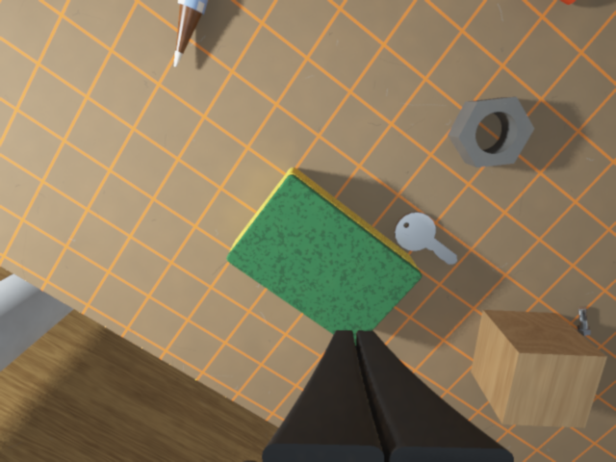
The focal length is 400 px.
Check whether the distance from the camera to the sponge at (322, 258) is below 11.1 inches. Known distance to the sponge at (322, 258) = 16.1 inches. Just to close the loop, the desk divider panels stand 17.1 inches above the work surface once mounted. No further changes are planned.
no
